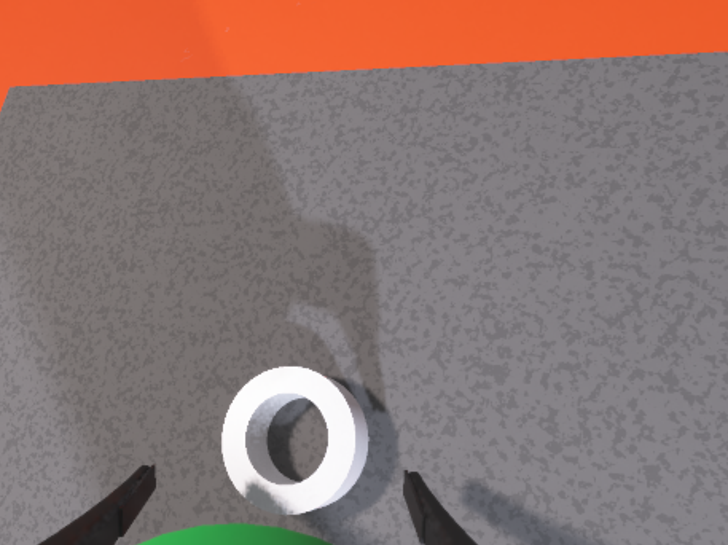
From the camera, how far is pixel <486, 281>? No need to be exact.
0.19 meters.

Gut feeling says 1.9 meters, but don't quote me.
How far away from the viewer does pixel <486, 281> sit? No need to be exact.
0.19 meters.

